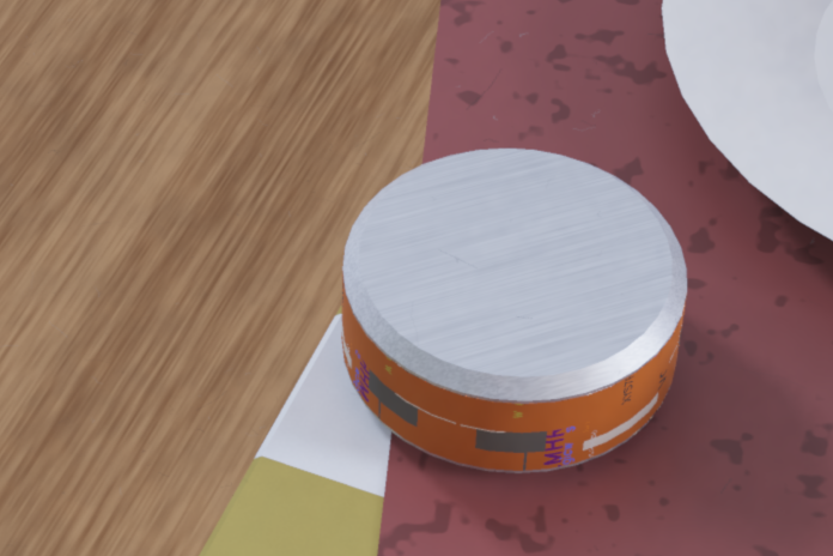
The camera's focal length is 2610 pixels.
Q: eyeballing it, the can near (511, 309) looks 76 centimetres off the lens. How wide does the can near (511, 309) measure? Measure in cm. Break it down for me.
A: Distance ≈ 63.2 cm
Opposite edges: (343, 306), (682, 314)
Apparent size = √((682 - 343)² + (314 - 306)²) = 339 px
Real size = distance × apparent size / focal length = 63.2 × 339 / 2610 = 8.2 cm
